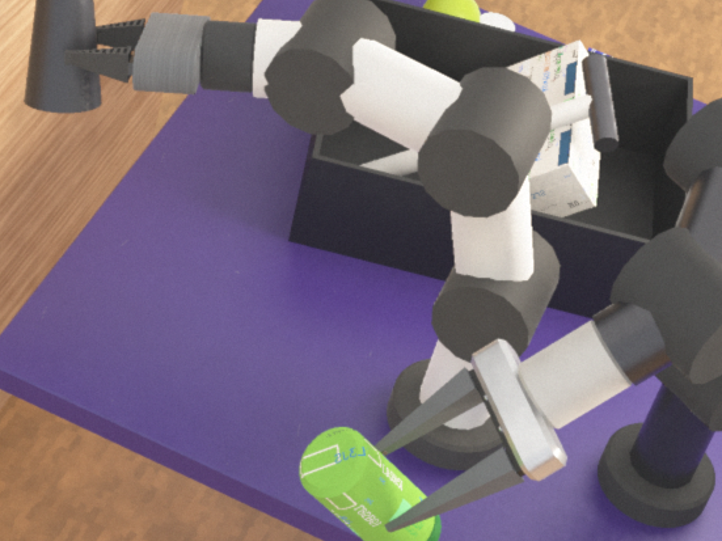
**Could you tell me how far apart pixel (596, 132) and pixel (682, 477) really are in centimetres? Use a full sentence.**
From pixel (596, 132) to pixel (682, 477) it is 38 centimetres.

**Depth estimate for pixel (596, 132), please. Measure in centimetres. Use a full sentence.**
Pixel (596, 132) sits 240 centimetres from the camera.

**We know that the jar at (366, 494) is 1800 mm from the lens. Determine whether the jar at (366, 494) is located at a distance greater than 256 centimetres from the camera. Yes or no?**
No.

